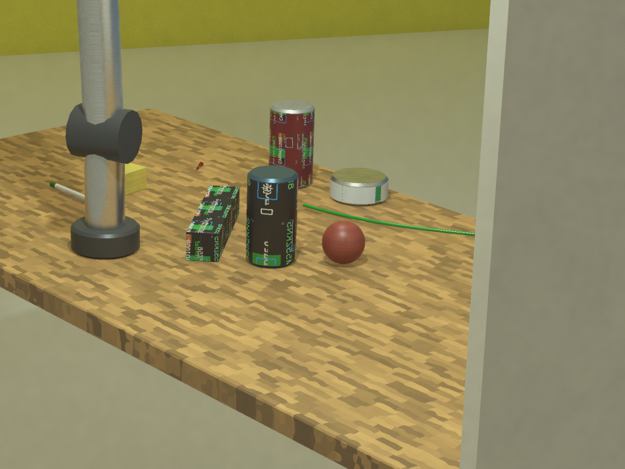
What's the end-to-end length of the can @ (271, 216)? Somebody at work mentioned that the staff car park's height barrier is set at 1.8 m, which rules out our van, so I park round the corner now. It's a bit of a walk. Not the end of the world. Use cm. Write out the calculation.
Distance ~ 216.9 cm
Opposite edges: (270, 268), (272, 166)
Span in the image = sqrt((272 - 270)**2 + (268 - 166)**2) = 102 px
Focal length ~ 1670 px
Real span = distance * span in the image / focal length = 216.9 * 102 / 1670 = 13.2 cm
